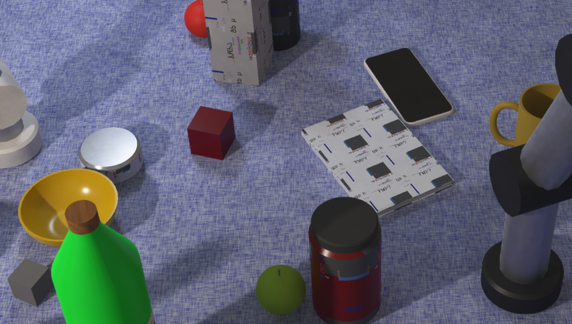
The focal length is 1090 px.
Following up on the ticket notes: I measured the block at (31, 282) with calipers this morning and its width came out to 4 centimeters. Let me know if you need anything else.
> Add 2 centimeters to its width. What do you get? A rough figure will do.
6 centimeters.
